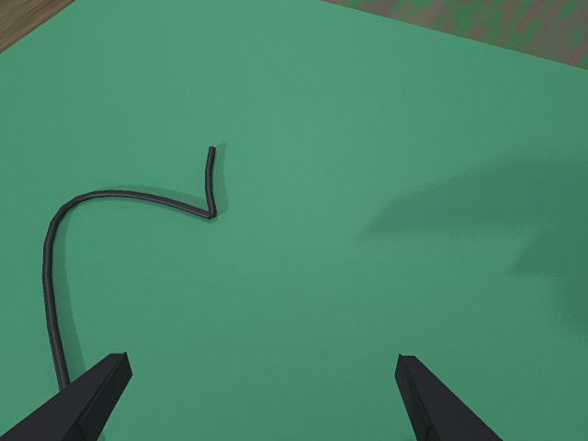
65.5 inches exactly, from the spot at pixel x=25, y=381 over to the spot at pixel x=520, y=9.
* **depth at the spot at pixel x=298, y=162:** 7.1 inches.
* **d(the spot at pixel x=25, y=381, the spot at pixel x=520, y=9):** 65.5 inches.
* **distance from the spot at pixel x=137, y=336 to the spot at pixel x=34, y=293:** 2.9 inches.
